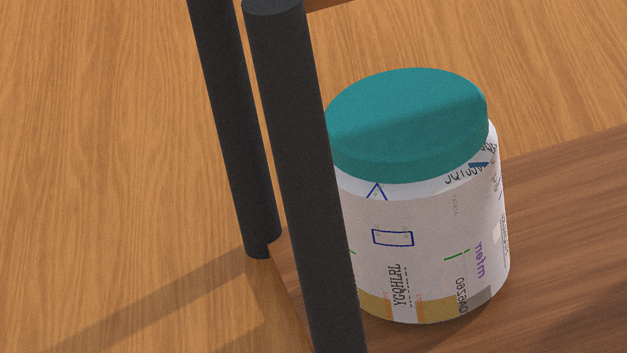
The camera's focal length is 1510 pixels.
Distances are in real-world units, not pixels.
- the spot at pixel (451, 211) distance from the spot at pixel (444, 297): 5 cm
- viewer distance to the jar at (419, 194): 65 cm
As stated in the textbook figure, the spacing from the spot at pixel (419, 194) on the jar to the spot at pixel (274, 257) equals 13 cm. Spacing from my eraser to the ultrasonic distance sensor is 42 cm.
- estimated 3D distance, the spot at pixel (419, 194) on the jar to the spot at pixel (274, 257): 13 cm
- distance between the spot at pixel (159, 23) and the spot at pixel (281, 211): 24 cm
